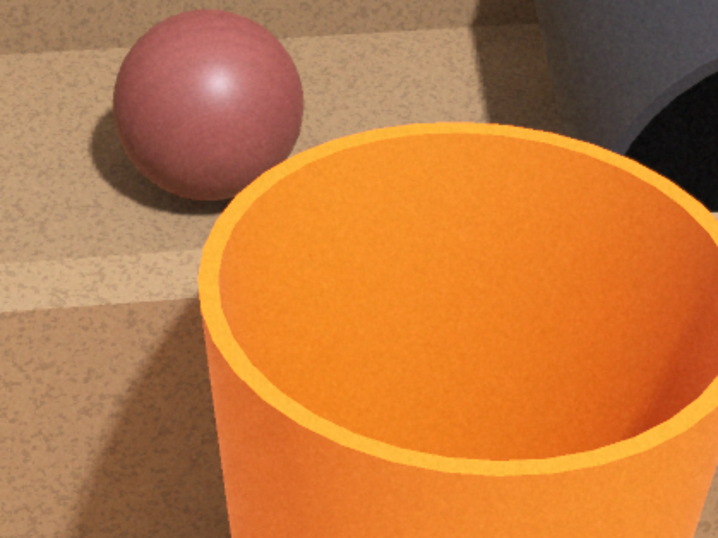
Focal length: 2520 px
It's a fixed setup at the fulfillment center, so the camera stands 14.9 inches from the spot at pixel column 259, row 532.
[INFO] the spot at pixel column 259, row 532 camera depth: 14.9 inches
